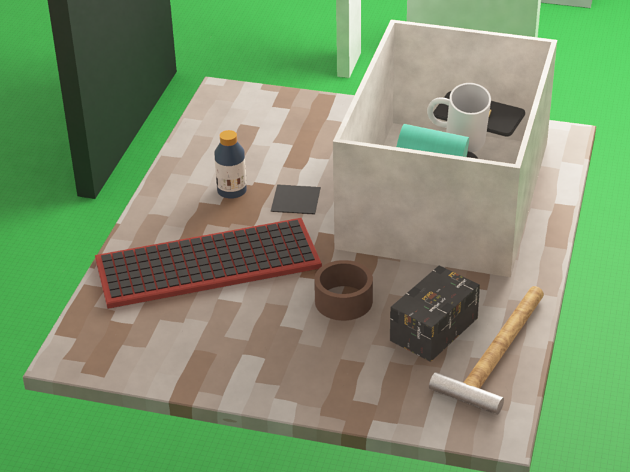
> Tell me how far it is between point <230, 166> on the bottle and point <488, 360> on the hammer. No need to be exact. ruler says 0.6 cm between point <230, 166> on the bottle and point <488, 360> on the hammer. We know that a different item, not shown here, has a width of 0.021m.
0.6 cm can't be right. It looks like about 0.6m.
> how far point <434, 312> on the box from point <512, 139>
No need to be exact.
Roughly 0.6m
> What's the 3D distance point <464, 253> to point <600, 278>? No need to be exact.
Roughly 1.1m
